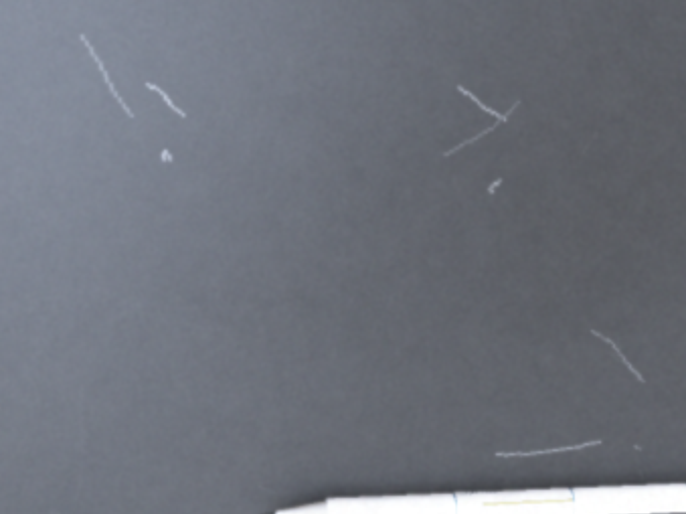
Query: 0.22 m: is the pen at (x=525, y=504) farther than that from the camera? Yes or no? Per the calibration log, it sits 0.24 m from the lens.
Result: Yes
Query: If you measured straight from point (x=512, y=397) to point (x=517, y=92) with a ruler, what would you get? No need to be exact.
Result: 0.09 m
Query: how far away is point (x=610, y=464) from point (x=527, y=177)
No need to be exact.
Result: 0.1 m
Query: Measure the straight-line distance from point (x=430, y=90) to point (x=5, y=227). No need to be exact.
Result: 0.11 m
